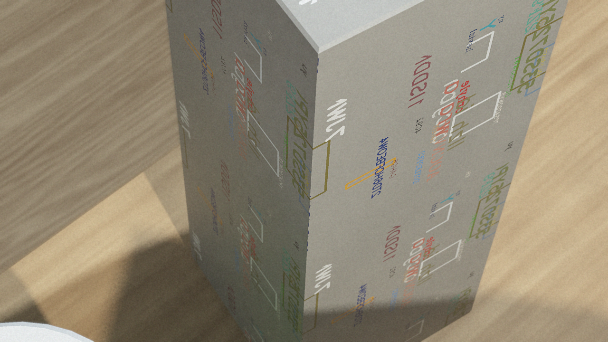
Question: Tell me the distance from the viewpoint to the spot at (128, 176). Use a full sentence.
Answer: Relative to the camera, the spot at (128, 176) sits at a depth of 1218 mm.

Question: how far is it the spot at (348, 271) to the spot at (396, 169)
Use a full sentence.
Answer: In the real scene, the spot at (348, 271) and the spot at (396, 169) are separated by 49 mm, point to point.

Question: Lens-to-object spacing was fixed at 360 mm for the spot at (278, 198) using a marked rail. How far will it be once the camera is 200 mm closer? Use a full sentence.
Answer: It works out to 160 mm.

